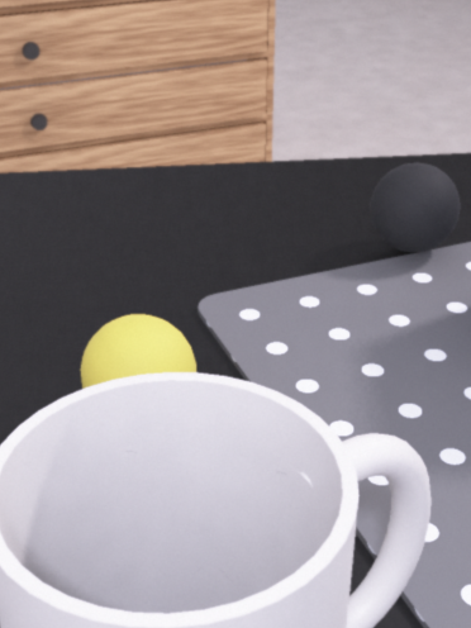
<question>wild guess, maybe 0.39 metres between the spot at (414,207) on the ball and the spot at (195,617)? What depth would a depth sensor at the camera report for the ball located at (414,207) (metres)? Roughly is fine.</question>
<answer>0.45 metres</answer>
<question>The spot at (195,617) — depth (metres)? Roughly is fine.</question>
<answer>0.16 metres</answer>
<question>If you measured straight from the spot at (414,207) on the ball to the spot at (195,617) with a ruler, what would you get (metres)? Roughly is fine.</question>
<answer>0.32 metres</answer>
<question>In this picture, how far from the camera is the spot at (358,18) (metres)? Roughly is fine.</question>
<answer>3.2 metres</answer>
